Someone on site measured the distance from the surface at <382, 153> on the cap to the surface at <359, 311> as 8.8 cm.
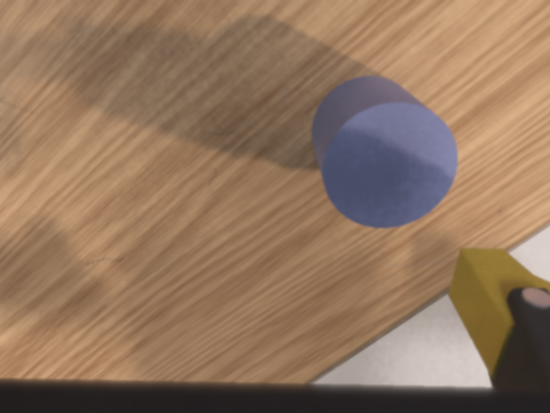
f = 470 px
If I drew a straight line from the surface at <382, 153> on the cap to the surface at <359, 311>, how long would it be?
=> 8.8 cm.
